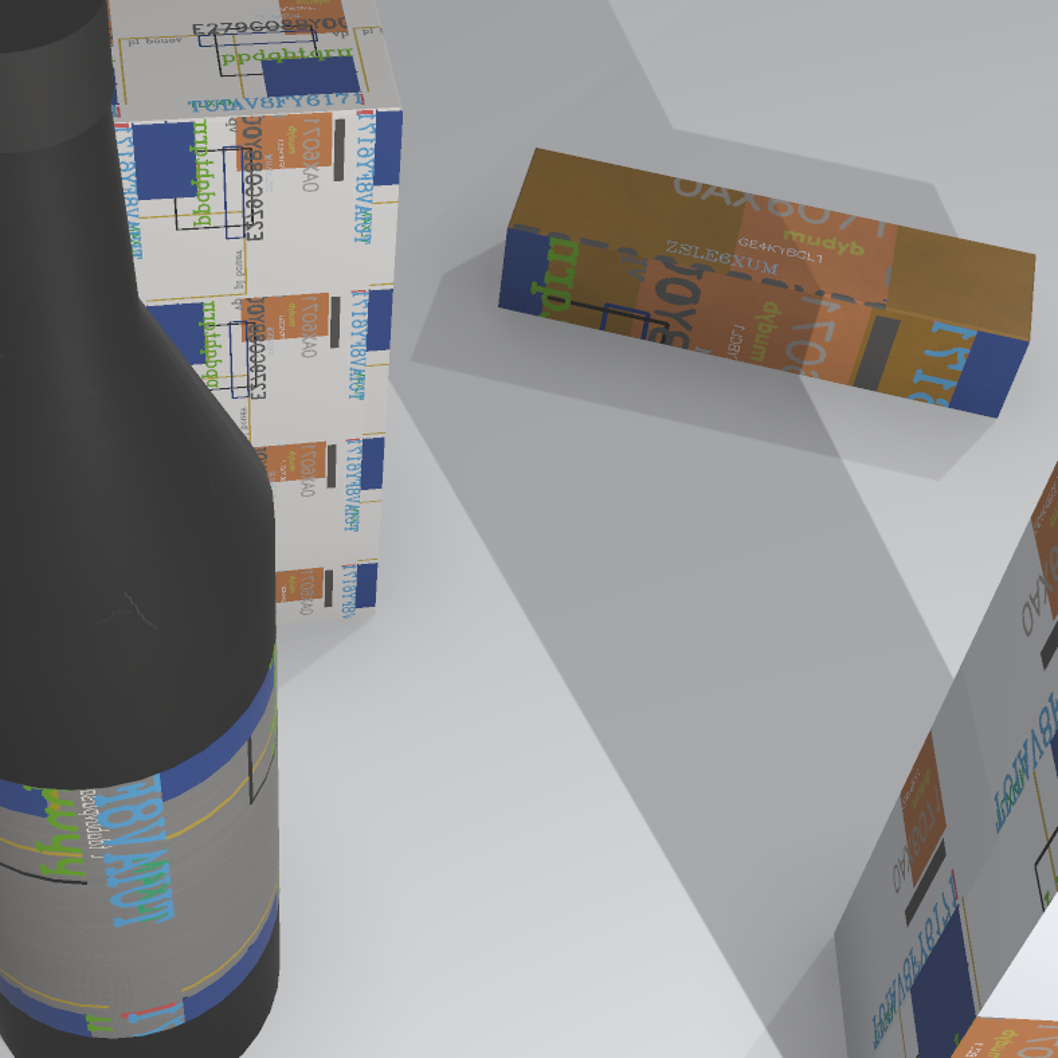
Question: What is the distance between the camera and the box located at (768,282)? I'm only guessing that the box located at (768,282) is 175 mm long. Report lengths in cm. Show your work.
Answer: Actual span ≈ 17.8 cm
Opposite edges: (510, 224), (1029, 339)
Span in pixels = √((1029 − 510)² + (339 − 224)²) = 532 px
Focal length ≈ 1860 px
Distance from the camera = focal length × actual span ÷ span in pixels = 1860 × 17.8 ÷ 532 = 62.2 cm
